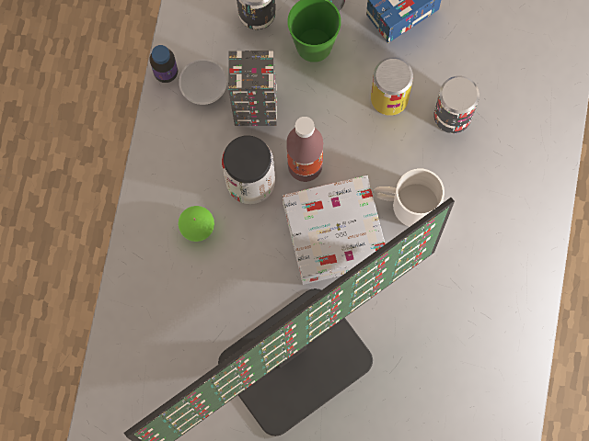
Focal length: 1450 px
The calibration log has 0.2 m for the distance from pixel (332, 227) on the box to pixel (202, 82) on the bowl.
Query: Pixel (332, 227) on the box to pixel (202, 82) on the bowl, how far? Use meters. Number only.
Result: 0.2
